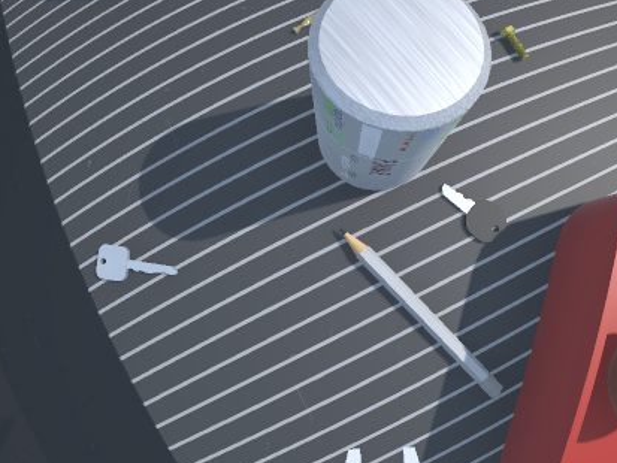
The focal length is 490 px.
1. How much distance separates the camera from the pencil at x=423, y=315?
Depth: 10.3 in.
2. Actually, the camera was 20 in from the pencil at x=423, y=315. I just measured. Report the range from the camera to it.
The depth is 20 in.
